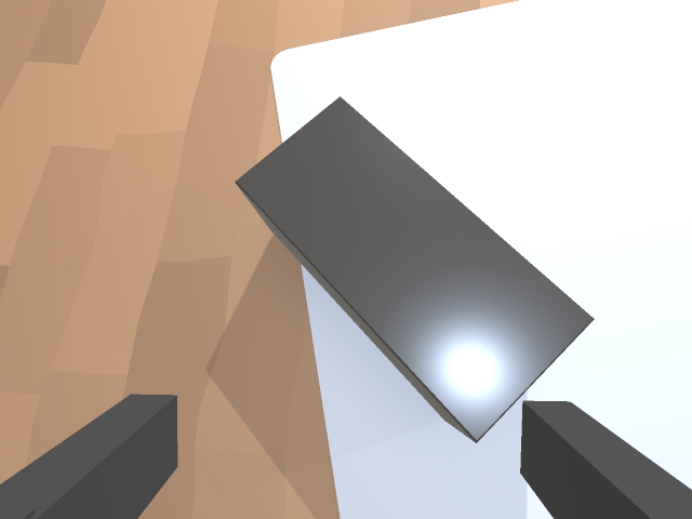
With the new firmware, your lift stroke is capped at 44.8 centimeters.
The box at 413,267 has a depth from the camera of 15.9 centimeters.
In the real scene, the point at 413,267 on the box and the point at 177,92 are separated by 23.7 centimeters, point to point.
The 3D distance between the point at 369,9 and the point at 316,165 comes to 19.3 centimeters.
